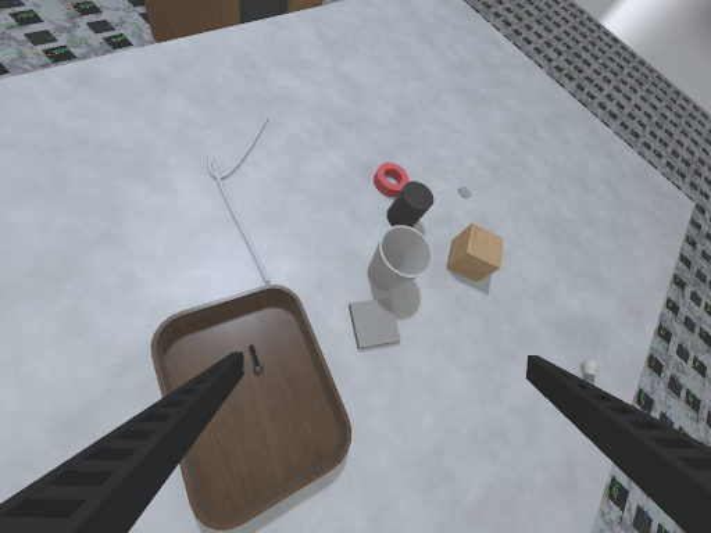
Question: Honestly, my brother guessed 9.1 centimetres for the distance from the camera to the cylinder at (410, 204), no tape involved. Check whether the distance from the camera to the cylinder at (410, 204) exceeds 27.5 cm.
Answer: yes

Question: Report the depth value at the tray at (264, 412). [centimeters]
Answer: Approximately 34.6 cm.

